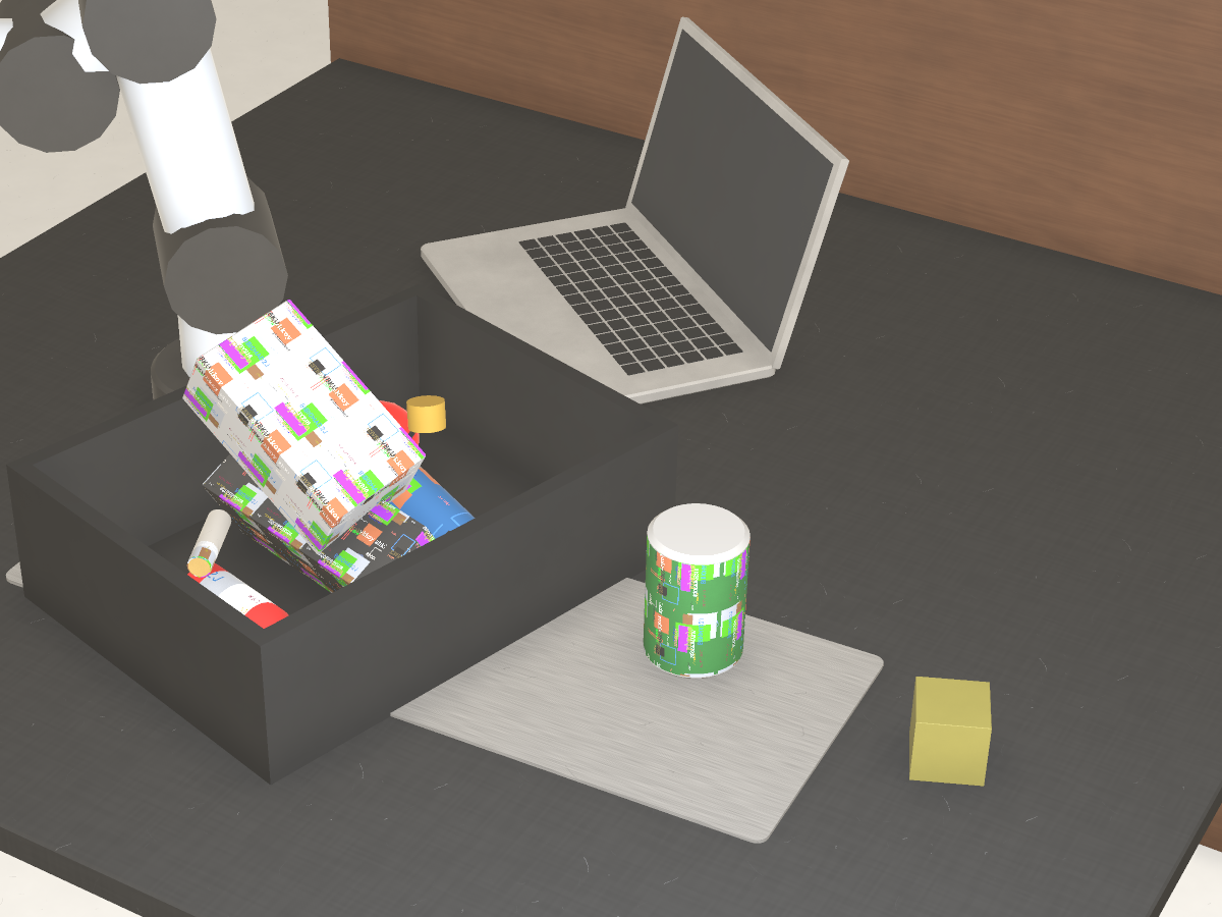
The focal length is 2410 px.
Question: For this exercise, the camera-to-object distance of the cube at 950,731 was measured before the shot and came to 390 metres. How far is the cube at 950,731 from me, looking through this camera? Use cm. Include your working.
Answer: 390 metres can't be right, so I'll go by the picture.
True size ~ 5.4 cm
Opposite edges: (910, 727), (990, 734)
Size in the image = sqrt((990 - 910)**2 + (734 - 727)**2) = 80 px
Distance = focal length * true size / size in the image = 2410 * 5.4 / 80 = 162.7 cm
